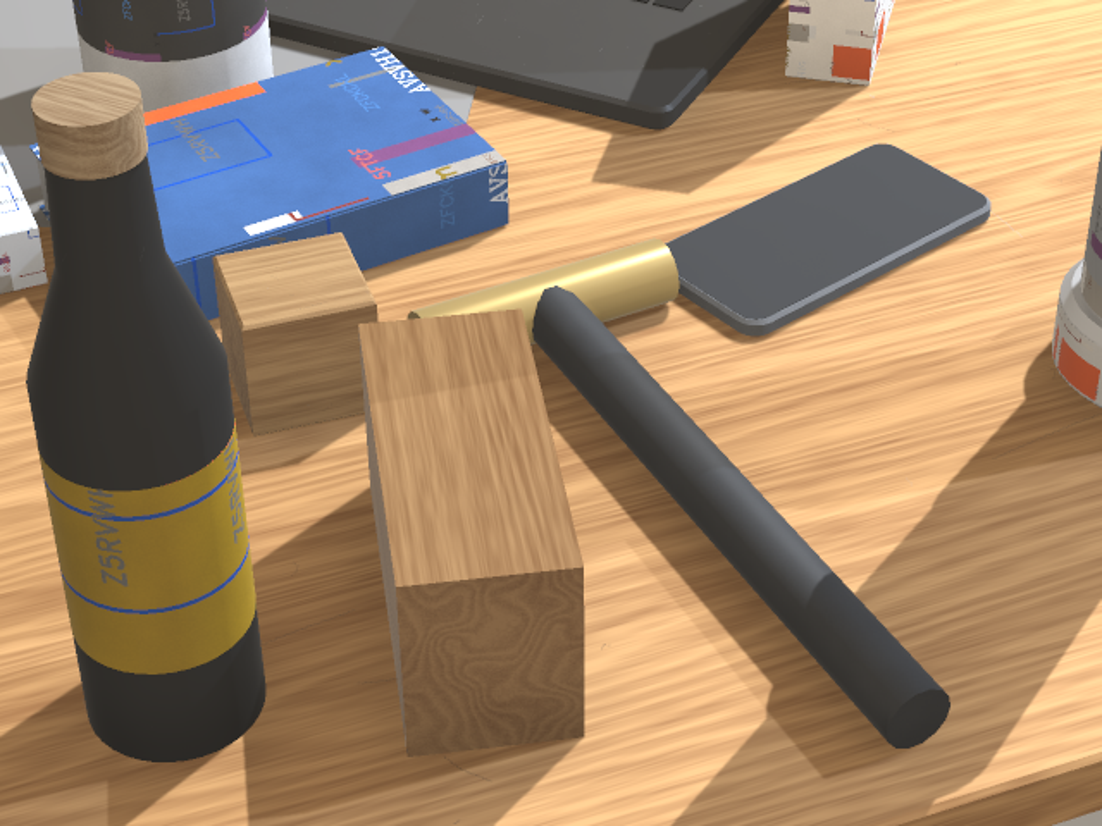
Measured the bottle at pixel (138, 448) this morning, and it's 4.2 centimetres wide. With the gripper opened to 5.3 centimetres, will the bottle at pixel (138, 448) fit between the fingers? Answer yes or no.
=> yes
